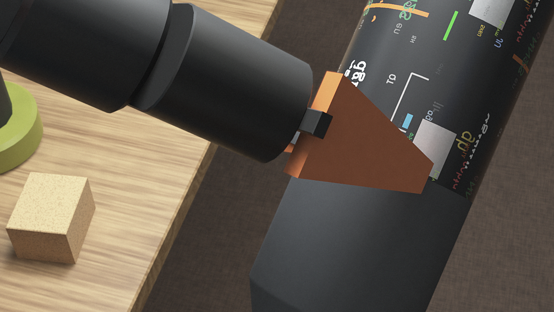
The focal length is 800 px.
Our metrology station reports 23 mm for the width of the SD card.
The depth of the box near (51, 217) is 678 mm.
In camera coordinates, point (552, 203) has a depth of 1755 mm.
